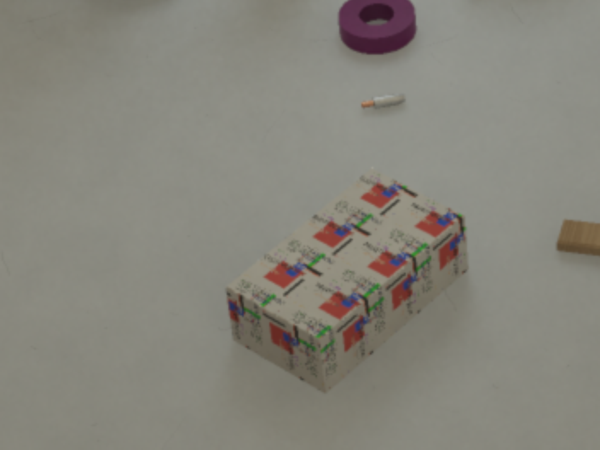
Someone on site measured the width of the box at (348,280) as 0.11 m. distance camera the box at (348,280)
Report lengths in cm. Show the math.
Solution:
True size = 11.0 cm (given)
Edges: (303, 226), (395, 331)
Apparent size = sqrt((395 - 303)^2 + (331 - 226)^2) = 140 px
Focal length: about 2720 px
Depth = focal length * true size / apparent size = 2720 * 11.0 / 140 = 213.7 cm
